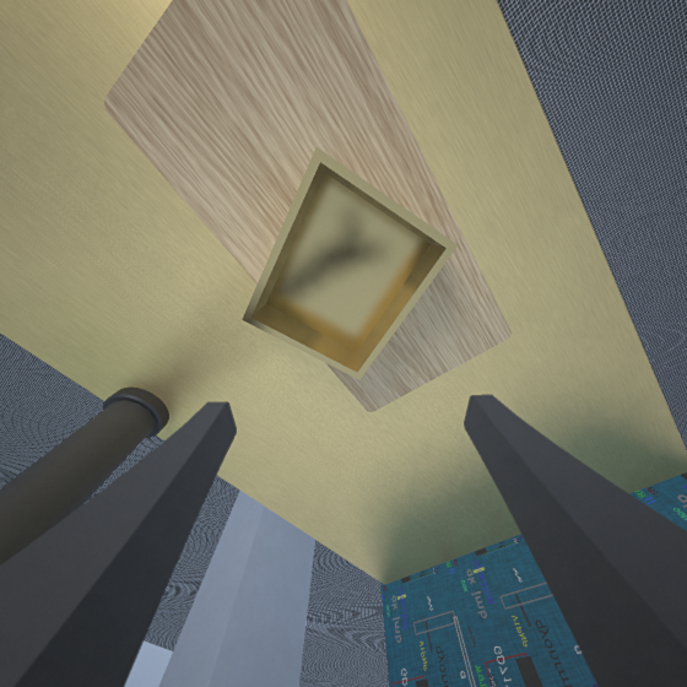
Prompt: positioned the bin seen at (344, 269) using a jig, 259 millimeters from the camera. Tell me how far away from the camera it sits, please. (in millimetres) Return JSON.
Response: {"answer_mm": 259}

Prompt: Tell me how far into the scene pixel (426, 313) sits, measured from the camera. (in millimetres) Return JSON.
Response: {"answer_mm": 280}

